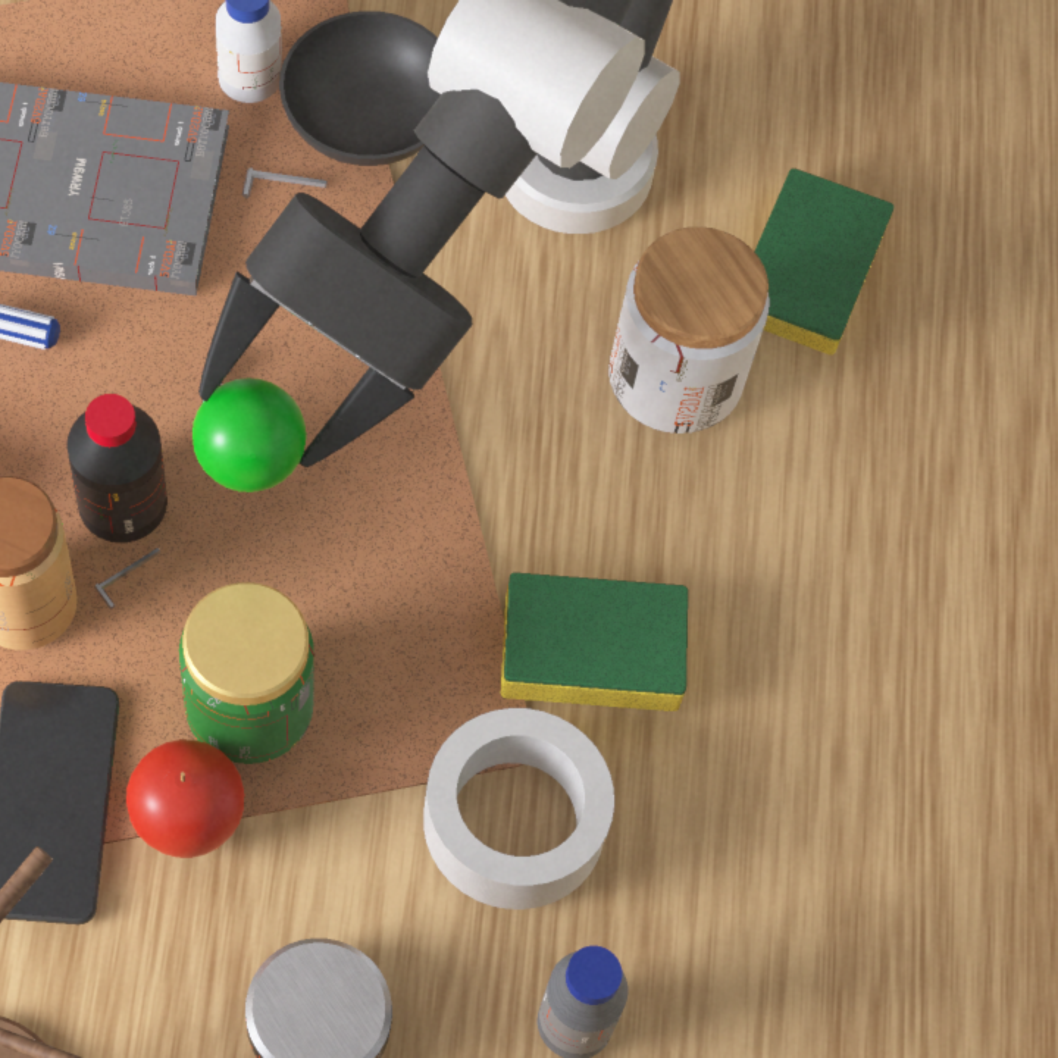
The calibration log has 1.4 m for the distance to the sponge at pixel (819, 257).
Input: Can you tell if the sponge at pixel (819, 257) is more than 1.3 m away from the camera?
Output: Yes
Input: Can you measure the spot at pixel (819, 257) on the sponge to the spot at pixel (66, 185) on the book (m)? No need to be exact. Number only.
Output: 0.4
